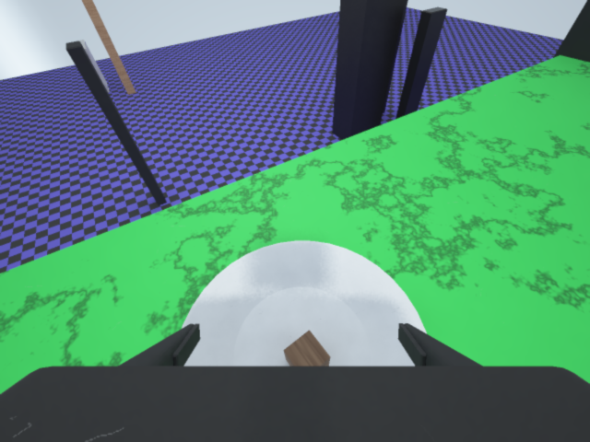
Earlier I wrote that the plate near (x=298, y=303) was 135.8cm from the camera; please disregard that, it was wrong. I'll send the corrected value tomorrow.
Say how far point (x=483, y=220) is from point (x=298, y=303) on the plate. roughly 26.3cm
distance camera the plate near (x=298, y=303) roughly 28.1cm
